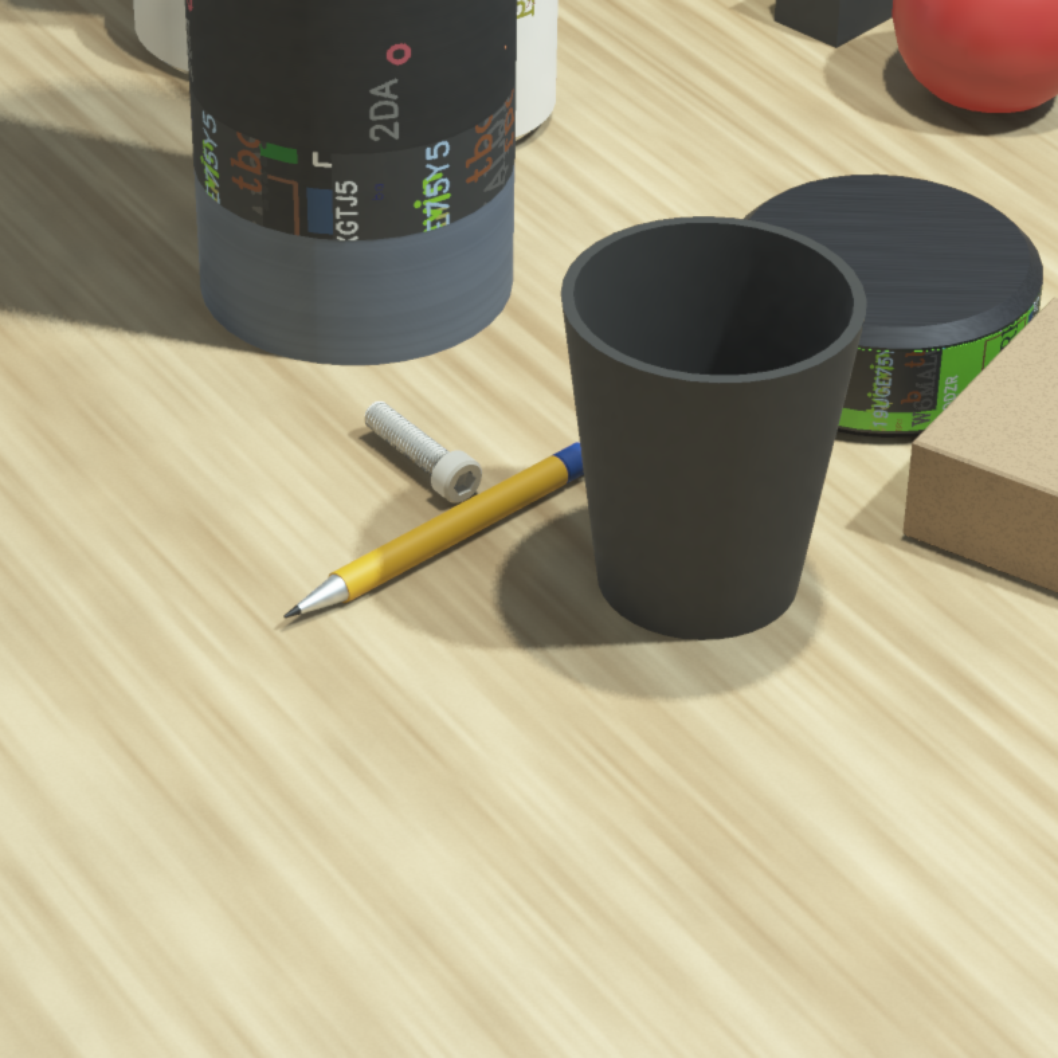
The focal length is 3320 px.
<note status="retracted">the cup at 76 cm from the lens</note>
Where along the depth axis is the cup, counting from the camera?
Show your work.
Physical size ≈ 10.2 cm
Edge pixels: (702, 216), (756, 630)
Size in pixels = sqrt((756 - 702)^2 + (630 - 216)^2) = 418 px
Depth = focal length * physical size / size in pixels = 3320 * 10.2 / 418 = 81.0 cm
